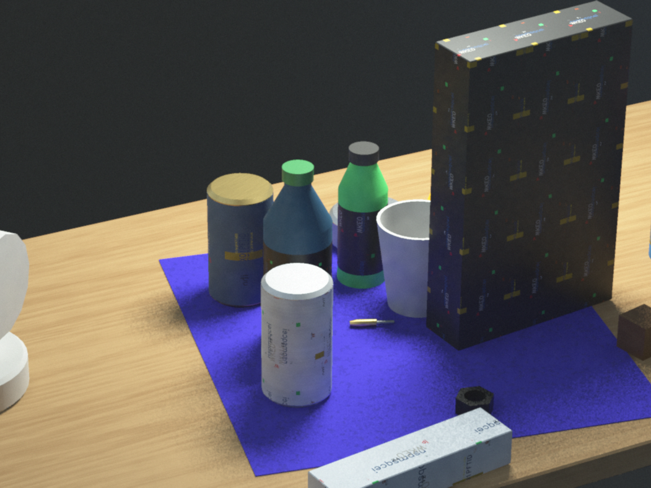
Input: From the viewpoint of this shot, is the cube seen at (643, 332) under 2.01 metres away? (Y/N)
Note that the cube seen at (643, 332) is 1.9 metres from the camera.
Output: Y
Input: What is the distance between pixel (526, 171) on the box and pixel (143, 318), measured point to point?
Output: 0.35 metres
